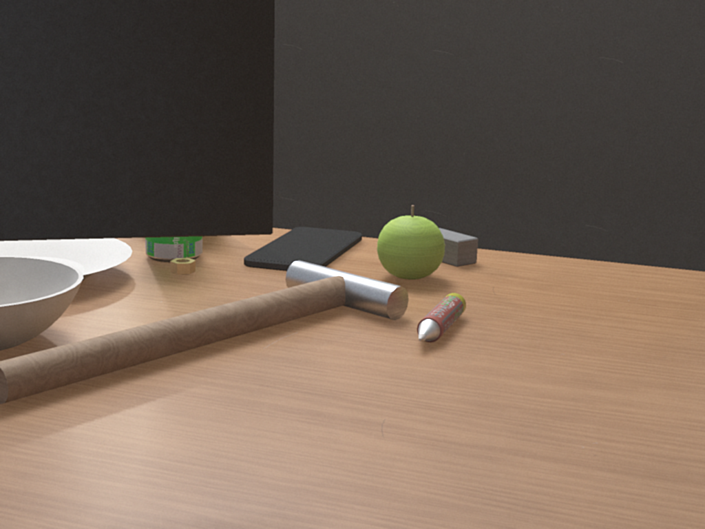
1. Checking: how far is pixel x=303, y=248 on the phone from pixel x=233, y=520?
523mm
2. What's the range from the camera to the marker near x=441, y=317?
753mm
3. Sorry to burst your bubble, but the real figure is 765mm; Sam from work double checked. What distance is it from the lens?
765mm
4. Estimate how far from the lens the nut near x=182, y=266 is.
928mm
